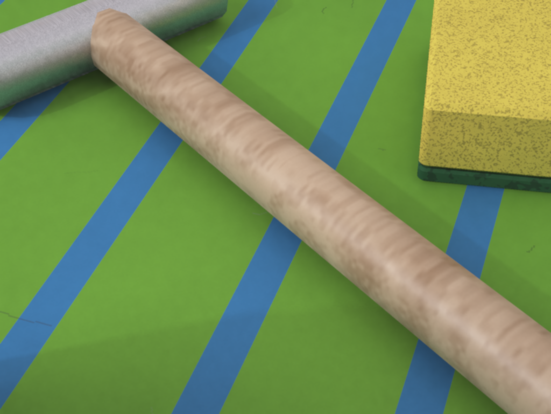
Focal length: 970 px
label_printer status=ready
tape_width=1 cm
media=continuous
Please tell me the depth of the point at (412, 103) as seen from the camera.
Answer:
38.2 cm
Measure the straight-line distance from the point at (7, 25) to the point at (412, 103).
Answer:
18.3 cm
